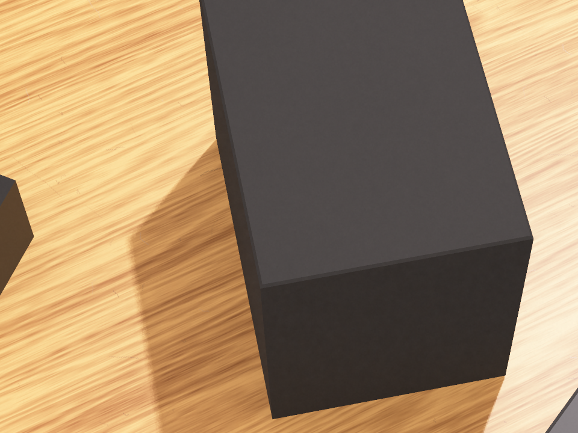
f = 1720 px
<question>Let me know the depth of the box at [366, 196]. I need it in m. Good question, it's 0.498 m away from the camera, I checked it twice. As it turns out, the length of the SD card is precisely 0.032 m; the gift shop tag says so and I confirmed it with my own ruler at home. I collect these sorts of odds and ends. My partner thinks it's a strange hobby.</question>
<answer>0.498</answer>
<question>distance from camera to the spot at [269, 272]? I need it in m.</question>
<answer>0.487</answer>
